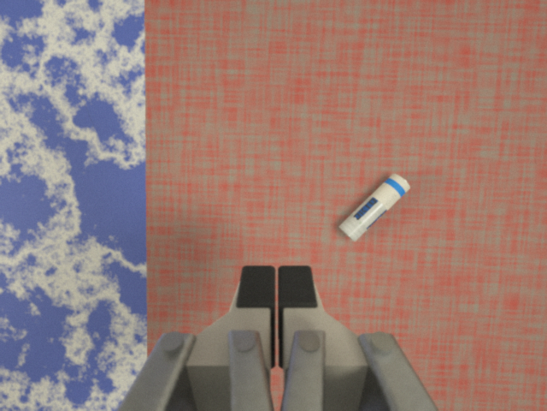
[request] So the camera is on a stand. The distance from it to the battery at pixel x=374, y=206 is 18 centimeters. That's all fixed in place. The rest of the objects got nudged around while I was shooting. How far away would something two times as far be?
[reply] 36 centimeters
